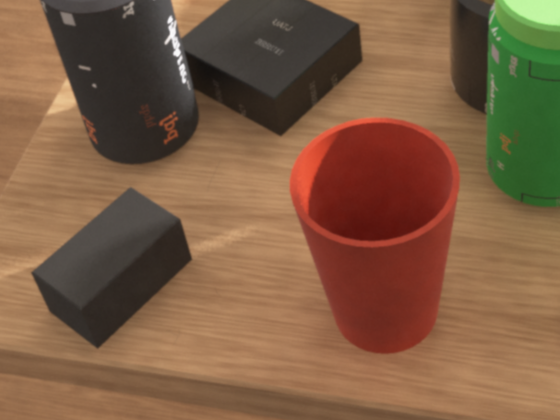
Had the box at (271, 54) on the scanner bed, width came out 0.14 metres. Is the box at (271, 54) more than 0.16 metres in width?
Nope
